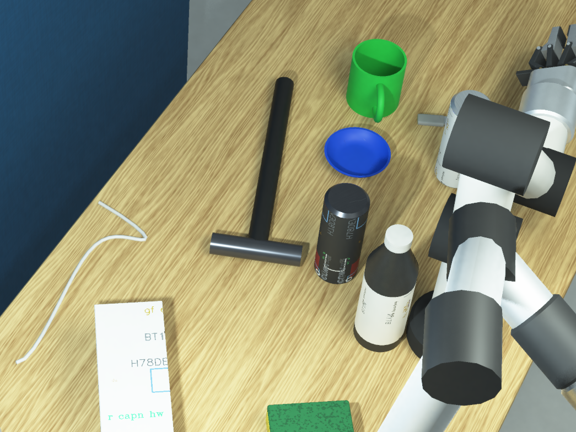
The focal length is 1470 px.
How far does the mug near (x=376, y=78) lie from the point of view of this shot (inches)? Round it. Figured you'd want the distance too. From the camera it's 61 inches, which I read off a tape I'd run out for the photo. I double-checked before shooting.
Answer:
61 inches
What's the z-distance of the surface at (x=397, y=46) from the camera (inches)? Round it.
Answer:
About 62 inches
